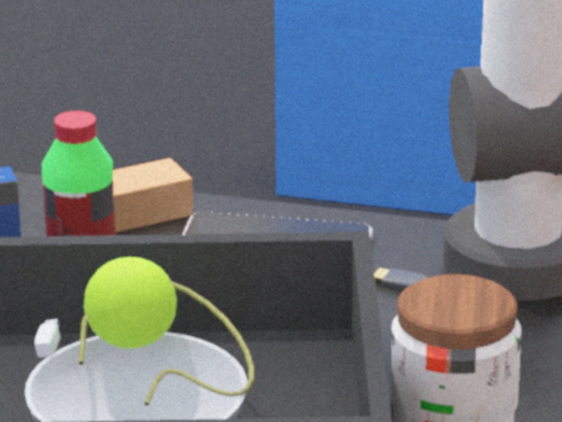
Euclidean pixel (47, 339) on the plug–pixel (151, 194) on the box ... 0.29 metres
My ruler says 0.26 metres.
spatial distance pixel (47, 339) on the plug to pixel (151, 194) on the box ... 0.26 metres
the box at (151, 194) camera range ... 1.67 metres
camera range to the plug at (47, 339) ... 1.43 metres
